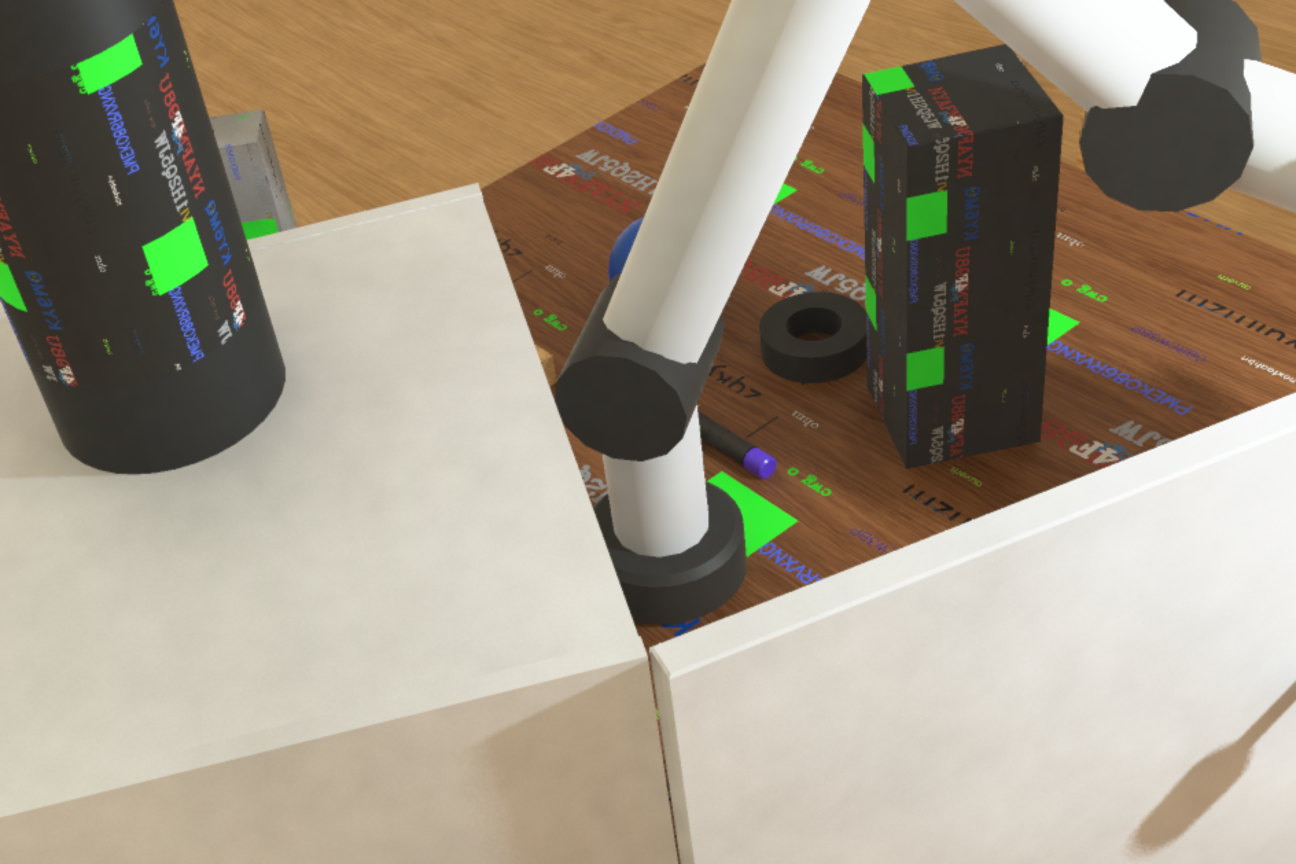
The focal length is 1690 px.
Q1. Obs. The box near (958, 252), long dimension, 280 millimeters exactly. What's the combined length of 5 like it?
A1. 1400 millimeters

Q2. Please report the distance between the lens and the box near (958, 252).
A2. Roughly 1087 millimeters

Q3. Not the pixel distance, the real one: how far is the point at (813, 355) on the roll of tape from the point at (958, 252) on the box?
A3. Roughly 206 millimeters

